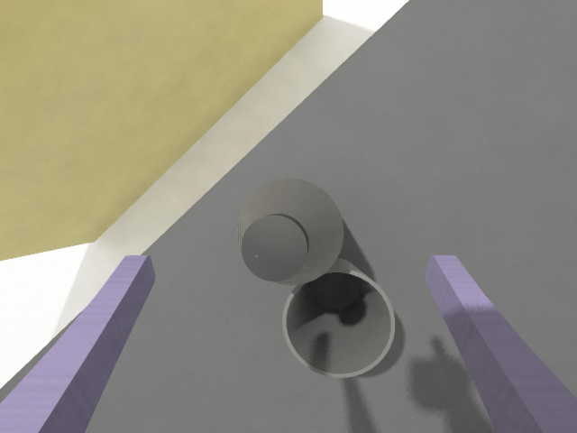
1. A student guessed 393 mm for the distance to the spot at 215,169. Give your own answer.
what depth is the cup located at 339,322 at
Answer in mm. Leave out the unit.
338
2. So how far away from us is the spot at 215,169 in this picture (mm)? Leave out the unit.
1172
